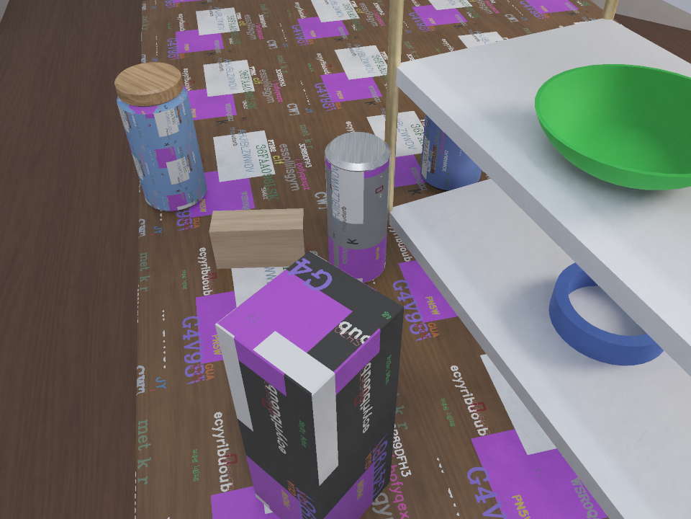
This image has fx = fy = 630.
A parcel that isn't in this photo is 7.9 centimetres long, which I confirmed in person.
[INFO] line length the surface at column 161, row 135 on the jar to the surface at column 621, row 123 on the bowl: 39.6 centimetres
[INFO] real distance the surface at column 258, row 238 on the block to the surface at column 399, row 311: 28.5 centimetres
